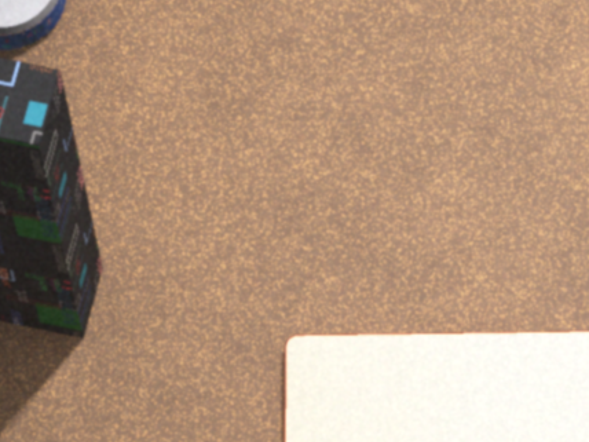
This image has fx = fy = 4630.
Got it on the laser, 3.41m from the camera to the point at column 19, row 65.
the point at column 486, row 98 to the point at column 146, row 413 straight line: 0.39m
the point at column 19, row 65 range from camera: 3.41m
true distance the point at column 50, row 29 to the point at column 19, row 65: 0.43m
